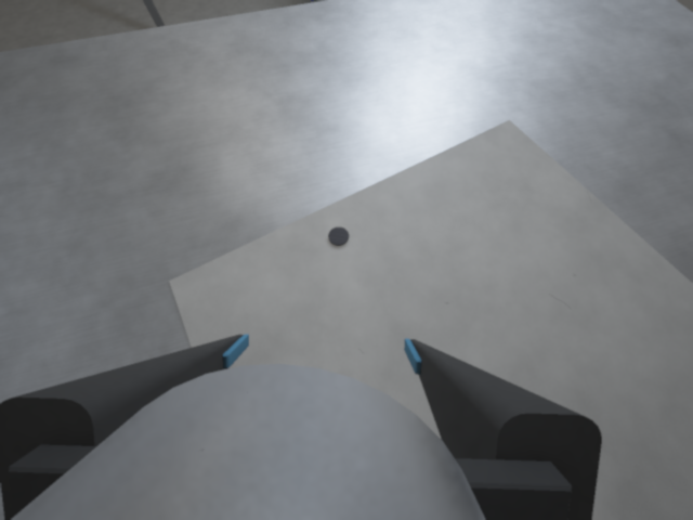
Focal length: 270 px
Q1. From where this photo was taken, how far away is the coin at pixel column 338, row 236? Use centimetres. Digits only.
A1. 25.2

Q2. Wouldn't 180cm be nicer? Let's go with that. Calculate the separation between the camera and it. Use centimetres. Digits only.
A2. 25.2

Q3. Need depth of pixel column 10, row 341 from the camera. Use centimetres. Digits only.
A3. 21.8

